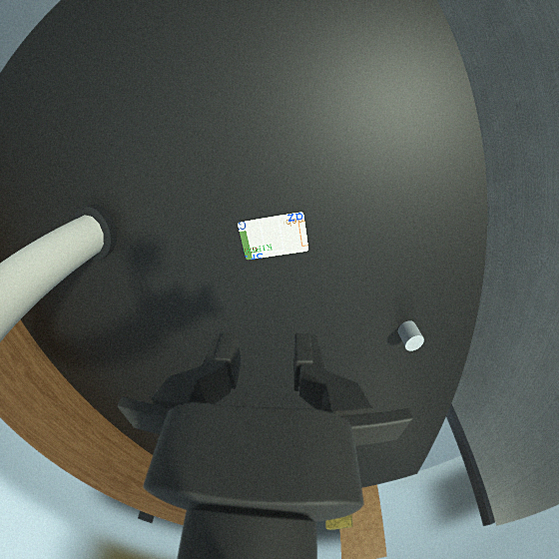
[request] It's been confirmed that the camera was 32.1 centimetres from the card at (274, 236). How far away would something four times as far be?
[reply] It works out to 128.4 centimetres.
